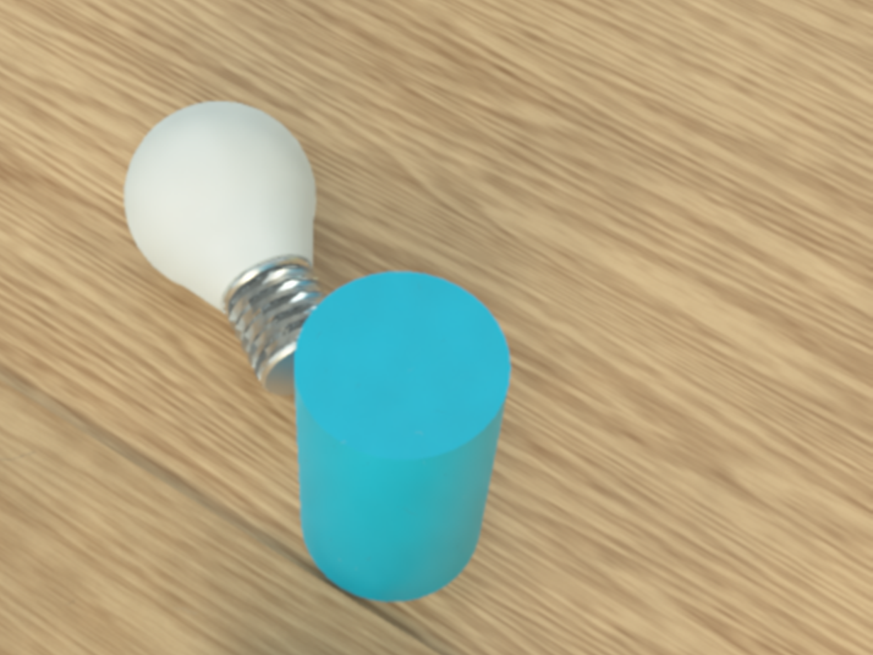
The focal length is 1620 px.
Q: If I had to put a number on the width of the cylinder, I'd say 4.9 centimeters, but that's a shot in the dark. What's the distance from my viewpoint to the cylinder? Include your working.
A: Physical size ≈ 4.3 cm
Edge pixels: (298, 436), (498, 436)
Size in the image = 498 − 298 = 200 px
Distance = focal length × physical size / size in the image = 1620 × 4.3 / 200 = 34.8 cm
